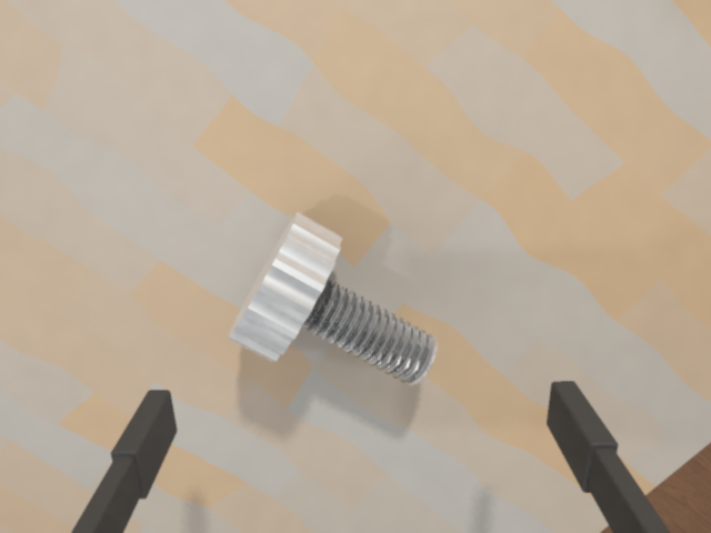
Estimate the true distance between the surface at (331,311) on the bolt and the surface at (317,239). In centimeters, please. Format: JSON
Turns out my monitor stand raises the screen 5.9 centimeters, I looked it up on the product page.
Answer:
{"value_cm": 2.5}
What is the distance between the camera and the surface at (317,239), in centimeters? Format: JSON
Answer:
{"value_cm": 16.6}
